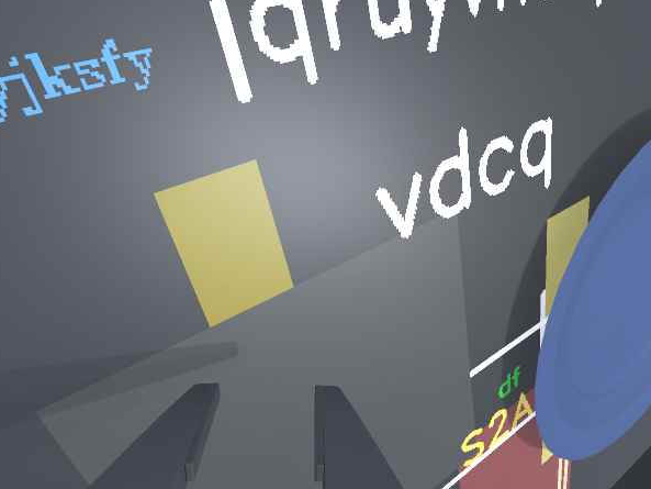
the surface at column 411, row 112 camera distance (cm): 13
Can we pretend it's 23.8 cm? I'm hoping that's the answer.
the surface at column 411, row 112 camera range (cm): 13
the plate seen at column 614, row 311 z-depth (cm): 24
